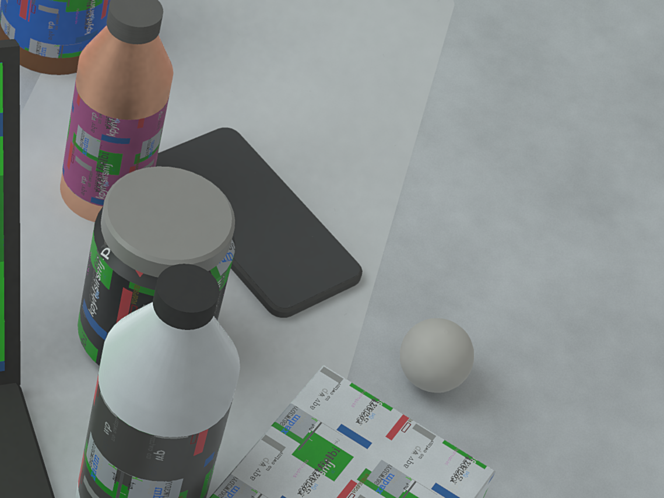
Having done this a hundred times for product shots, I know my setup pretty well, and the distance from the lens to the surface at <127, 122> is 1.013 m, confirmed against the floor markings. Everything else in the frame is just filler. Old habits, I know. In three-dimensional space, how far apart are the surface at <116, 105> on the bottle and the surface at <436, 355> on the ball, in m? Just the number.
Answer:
0.199
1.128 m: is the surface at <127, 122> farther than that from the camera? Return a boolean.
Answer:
False
